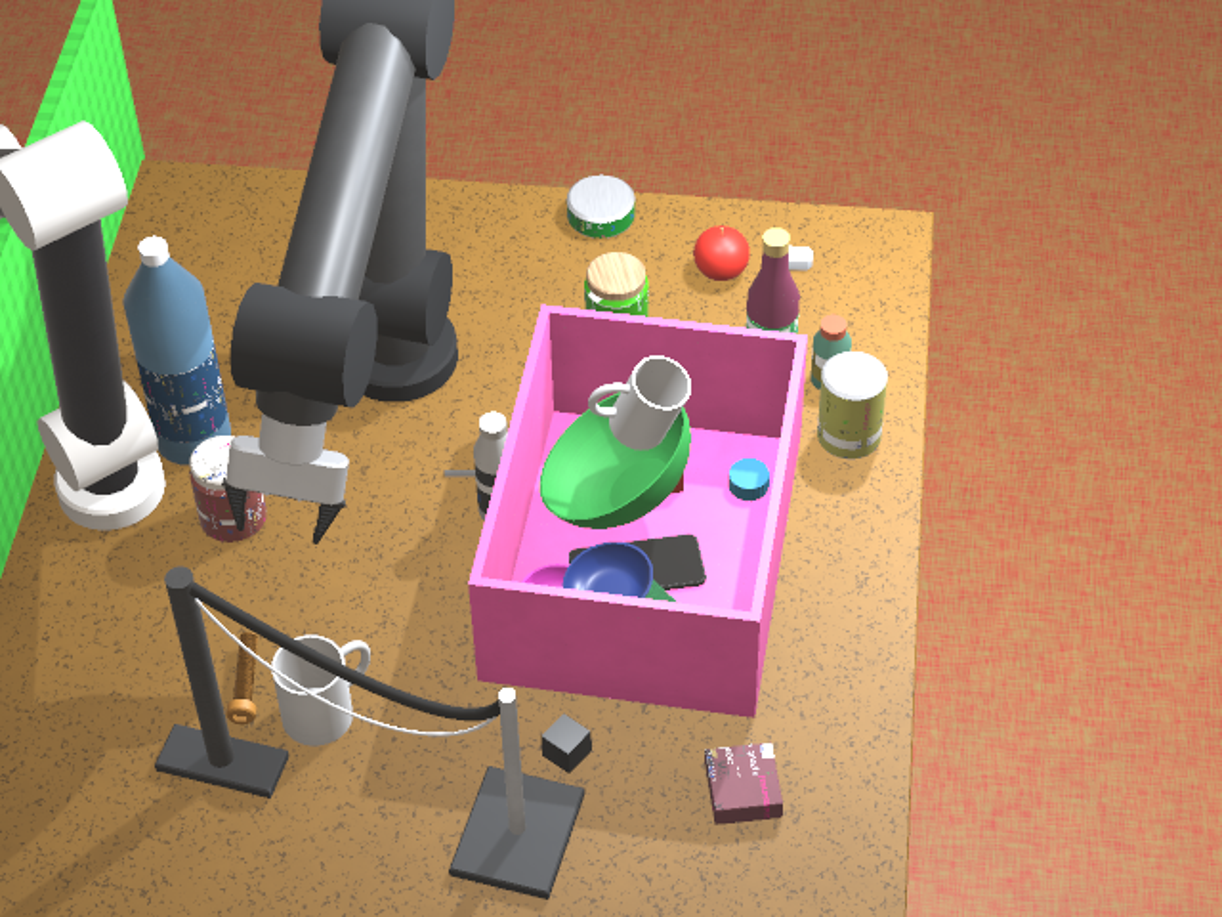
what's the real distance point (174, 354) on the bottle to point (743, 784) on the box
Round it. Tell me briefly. They're about 78 centimeters apart.
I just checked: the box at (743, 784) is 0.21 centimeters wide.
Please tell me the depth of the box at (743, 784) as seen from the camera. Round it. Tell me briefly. The depth is 257 centimeters.
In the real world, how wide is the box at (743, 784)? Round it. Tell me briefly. It looks closer to 7 centimeters, so I'd double-check that 0.21 centimeters.
